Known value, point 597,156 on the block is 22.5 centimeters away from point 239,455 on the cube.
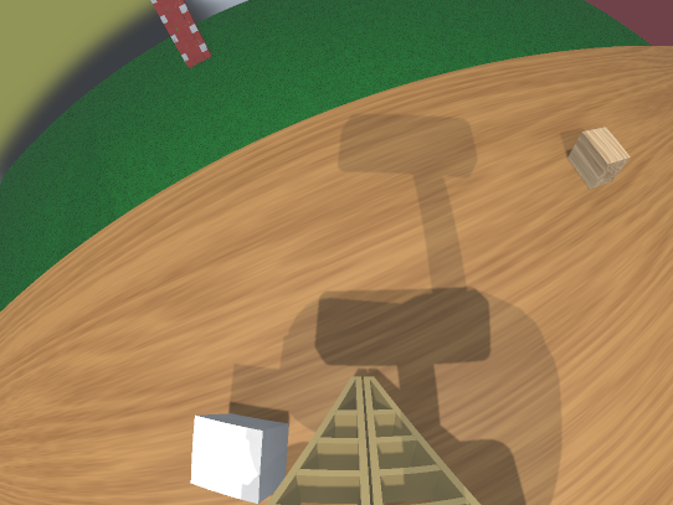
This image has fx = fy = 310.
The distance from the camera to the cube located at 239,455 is 9.2 centimeters.
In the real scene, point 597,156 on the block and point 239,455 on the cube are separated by 22.5 centimeters, point to point.
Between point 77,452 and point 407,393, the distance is 21.6 centimeters.
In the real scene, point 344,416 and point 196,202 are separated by 15.9 centimeters, point to point.
